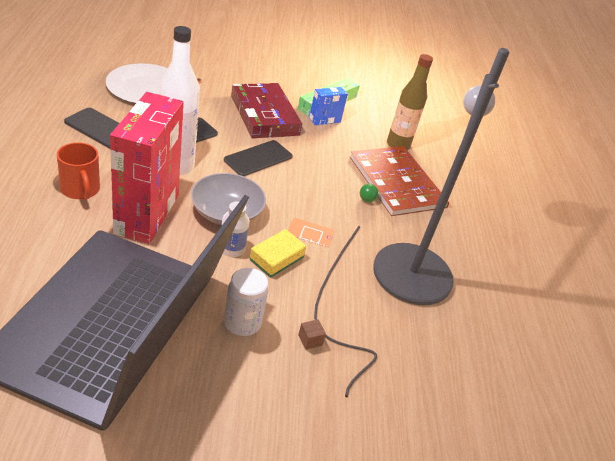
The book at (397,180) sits 1402 mm from the camera.
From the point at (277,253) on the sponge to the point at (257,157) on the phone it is 318 mm.
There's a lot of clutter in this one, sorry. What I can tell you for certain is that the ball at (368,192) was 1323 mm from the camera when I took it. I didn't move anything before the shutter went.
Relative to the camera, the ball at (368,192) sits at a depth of 1323 mm.
